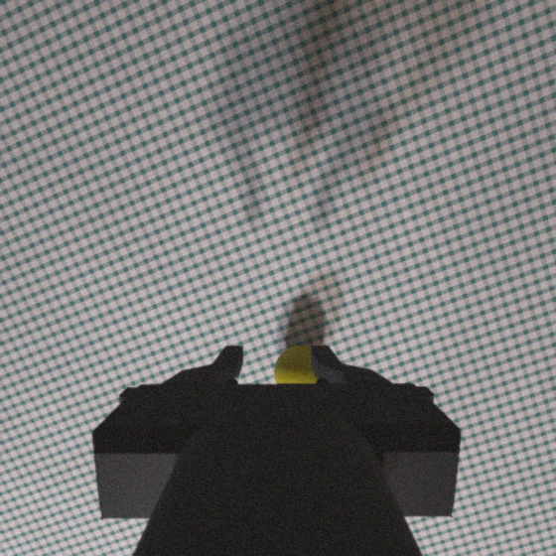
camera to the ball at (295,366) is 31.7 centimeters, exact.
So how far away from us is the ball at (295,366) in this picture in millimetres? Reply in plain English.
The camera depth at the ball at (295,366) is 317 millimeters.
